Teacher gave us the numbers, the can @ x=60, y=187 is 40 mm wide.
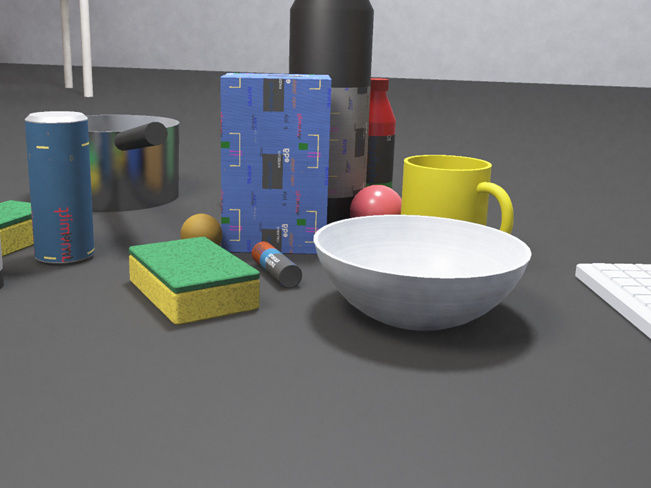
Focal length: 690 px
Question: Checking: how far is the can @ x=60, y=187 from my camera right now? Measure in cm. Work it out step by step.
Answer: Real size = 4.0 cm (from the question)
Endpoints: (30, 189), (91, 186)
Apparent size = sqrt((91 - 30)^2 + (189 - 186)^2) = 61 px
Depth = focal length * real size / apparent size = 690 * 4.0 / 61 = 45.2 cm
